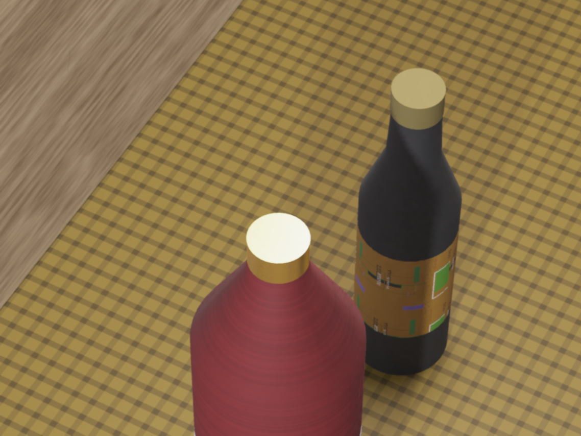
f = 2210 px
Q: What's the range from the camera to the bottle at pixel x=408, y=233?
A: 1.26 m
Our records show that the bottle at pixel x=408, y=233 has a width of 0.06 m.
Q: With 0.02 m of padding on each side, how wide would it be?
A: 0.1 m
